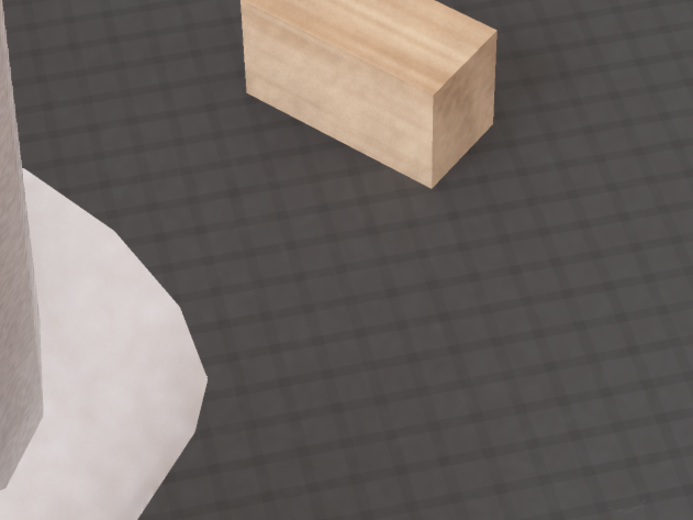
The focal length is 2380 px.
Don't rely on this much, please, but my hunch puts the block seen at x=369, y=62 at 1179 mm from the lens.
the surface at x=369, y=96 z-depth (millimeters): 609
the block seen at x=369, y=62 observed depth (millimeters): 600
